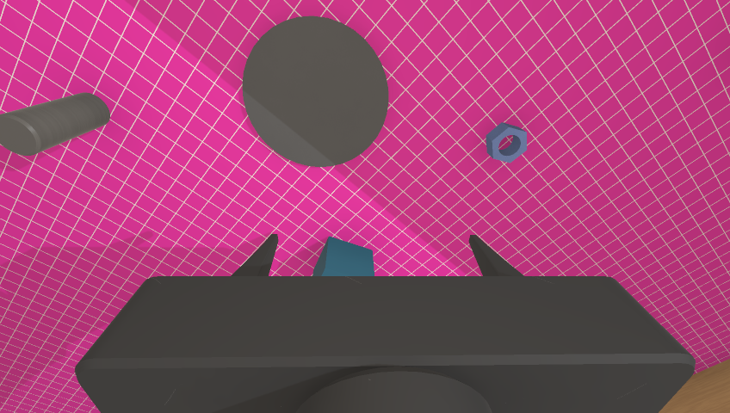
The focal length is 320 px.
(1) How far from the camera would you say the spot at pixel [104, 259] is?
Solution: 301 mm
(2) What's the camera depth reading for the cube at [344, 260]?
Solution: 275 mm
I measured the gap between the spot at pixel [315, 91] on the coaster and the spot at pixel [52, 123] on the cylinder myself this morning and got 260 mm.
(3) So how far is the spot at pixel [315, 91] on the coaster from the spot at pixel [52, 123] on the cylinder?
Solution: 260 mm
